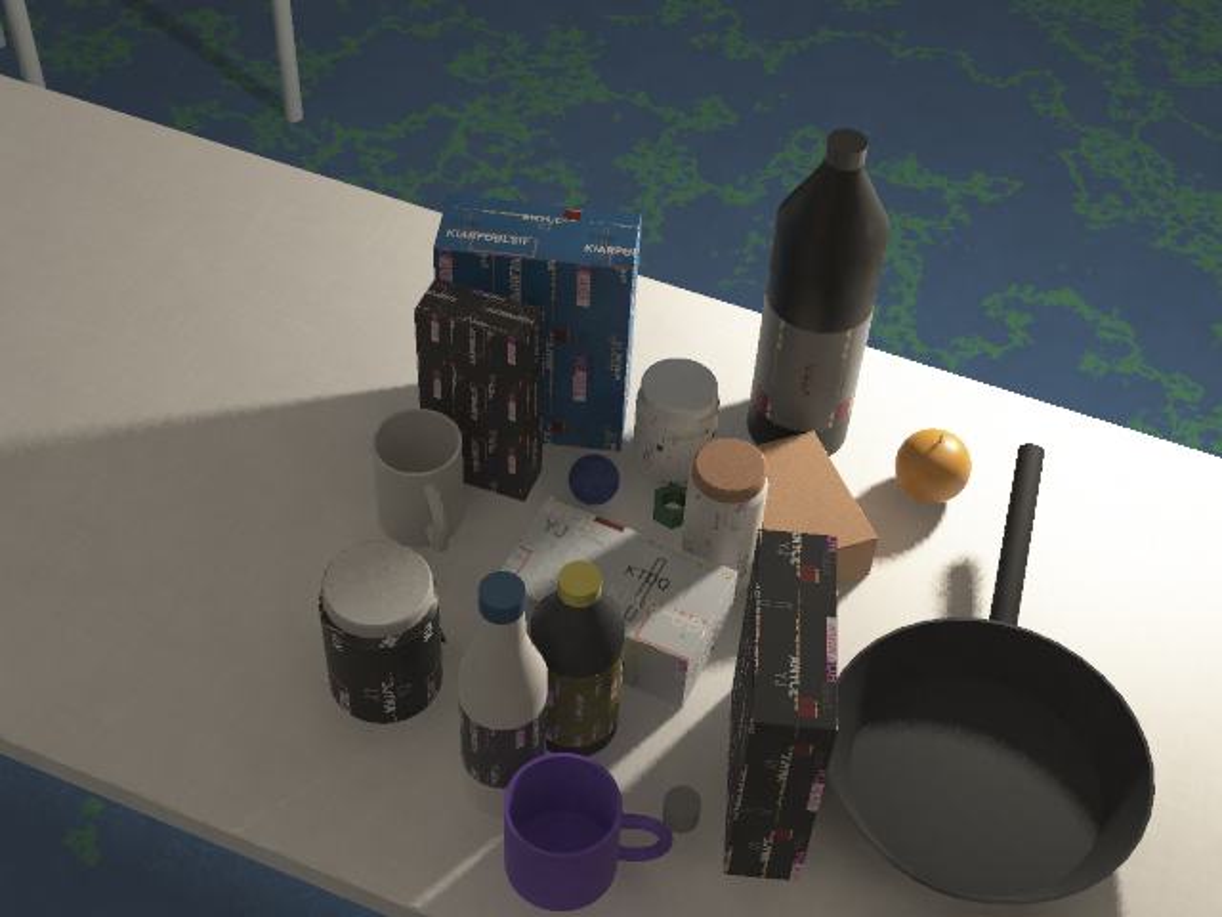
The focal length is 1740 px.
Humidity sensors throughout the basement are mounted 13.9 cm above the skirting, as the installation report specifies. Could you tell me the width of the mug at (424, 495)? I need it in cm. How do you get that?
Distance ≈ 137.3 cm
Opposite edges: (375, 483), (462, 478)
Size in the image = √((462 - 375)² + (483 - 478)²) = 87 px
True size = distance · size in the image / focal length = 137.3 · 87 / 1740 = 6.9 cm
